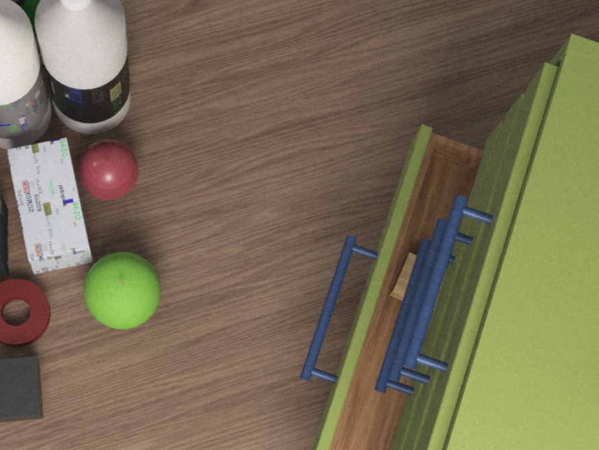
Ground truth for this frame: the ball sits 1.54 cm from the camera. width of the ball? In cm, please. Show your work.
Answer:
1.54 cm can't be right, so I'll go by the picture.
Distance from the camera ≈ 154.4 cm
Edges: (78, 169), (138, 169)
Size in pixels = 138 − 78 = 60 px
Focal length ≈ 1430 px
Actual size = distance from the camera × size in pixels / focal length = 154.4 × 60 / 1430 = 6.5 cm
